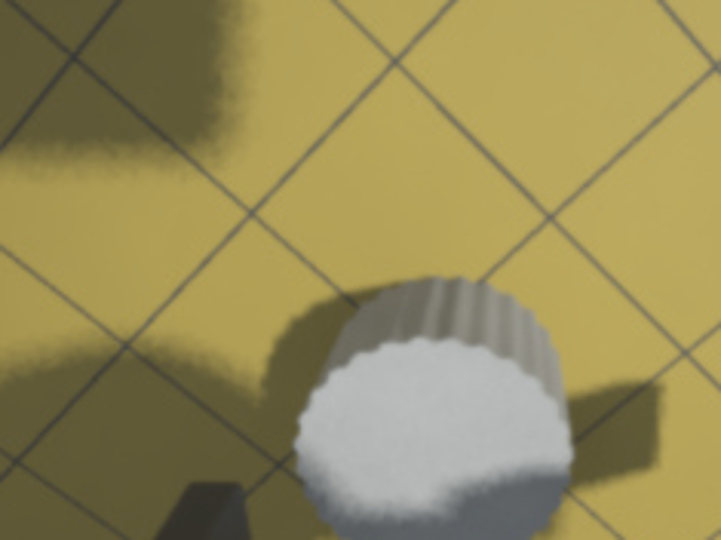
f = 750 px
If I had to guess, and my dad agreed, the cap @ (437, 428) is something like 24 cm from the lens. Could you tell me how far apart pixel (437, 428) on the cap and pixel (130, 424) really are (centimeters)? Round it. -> Looks like 7 cm.
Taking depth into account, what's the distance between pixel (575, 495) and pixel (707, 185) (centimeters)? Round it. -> roughly 7 cm
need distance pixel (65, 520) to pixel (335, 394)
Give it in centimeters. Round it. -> roughly 8 cm
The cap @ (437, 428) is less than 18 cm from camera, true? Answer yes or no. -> Yes.
